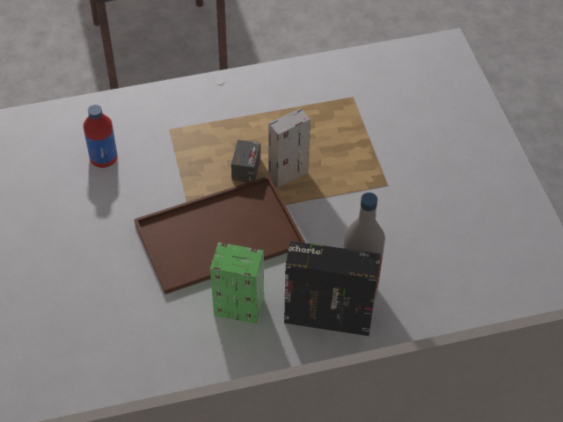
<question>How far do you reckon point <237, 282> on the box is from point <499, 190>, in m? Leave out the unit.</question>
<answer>0.66</answer>
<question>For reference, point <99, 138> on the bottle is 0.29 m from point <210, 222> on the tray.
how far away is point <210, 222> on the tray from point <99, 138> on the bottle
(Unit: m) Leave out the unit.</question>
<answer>0.29</answer>
